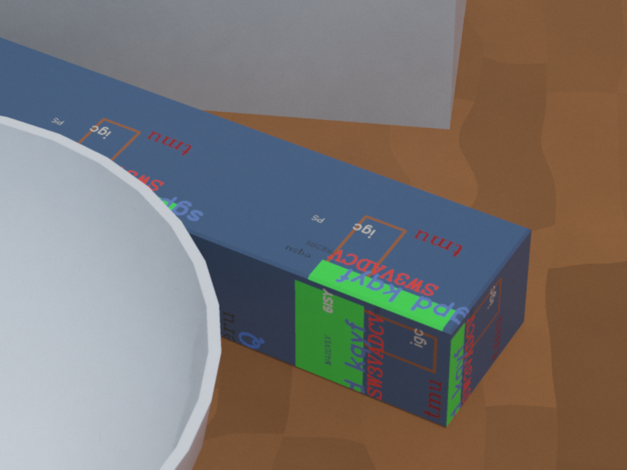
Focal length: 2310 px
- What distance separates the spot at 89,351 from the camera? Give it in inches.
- About 24.3 inches.
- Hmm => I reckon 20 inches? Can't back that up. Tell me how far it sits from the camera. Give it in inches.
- Around 24.3 inches.
